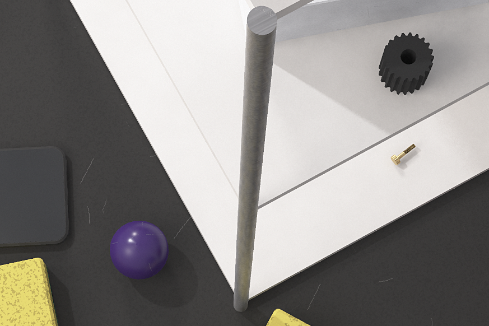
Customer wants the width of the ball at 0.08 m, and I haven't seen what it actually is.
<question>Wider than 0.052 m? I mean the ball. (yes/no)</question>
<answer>No.</answer>
